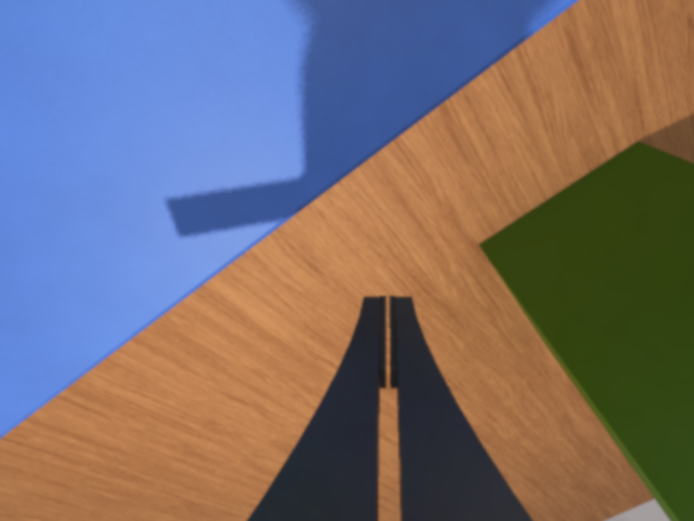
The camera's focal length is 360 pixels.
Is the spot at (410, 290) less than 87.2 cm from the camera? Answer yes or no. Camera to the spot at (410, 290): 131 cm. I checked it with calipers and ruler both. no
